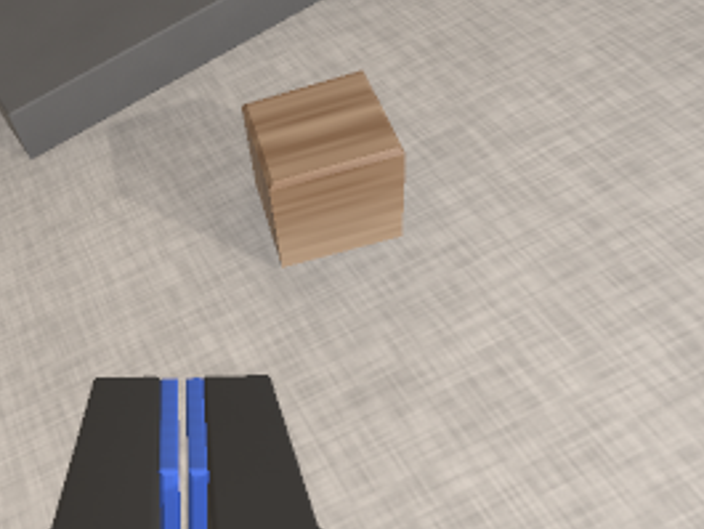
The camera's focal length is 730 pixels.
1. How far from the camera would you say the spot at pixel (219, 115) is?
26.7 cm.
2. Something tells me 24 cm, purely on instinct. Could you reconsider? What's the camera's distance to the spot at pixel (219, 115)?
26.7 cm.
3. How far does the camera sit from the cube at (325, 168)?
19.8 cm.
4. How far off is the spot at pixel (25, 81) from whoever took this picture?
25.1 cm.
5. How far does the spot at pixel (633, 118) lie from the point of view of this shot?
25.5 cm.
